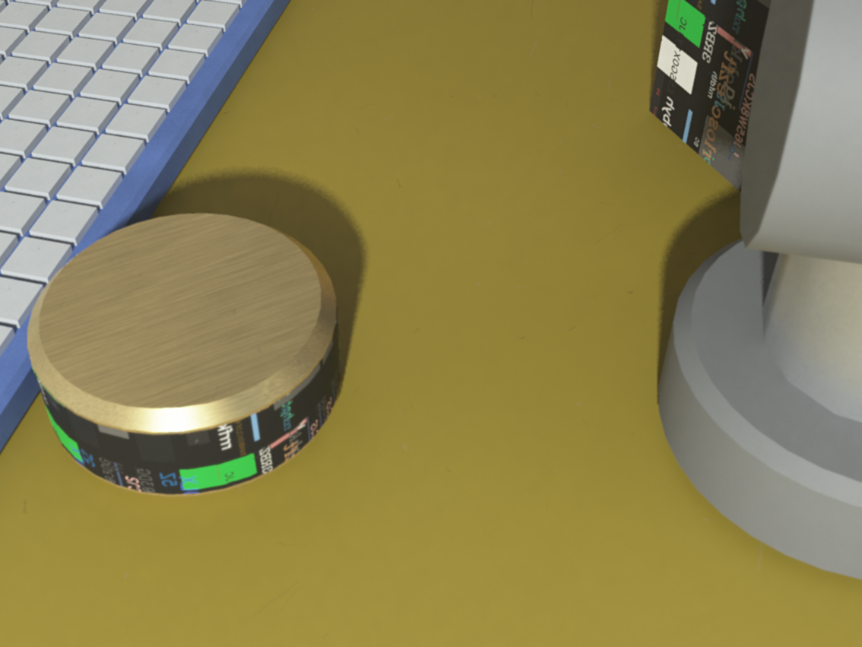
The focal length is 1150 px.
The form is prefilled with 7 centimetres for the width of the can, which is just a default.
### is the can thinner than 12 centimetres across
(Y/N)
Y.

